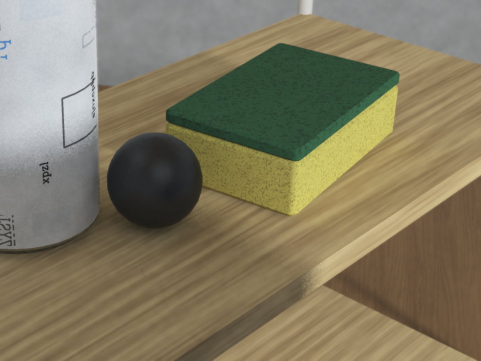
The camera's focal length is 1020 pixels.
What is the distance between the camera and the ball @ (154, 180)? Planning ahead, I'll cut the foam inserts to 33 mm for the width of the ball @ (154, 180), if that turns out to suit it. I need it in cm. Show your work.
Actual size ≈ 3.9 cm
Endpoints: (121, 214), (188, 146)
Apparent size = √((188 − 121)² + (214 − 146)²) = 95 px
Distance from the camera = focal length × actual size / apparent size = 1020 × 3.9 / 95 = 41.9 cm
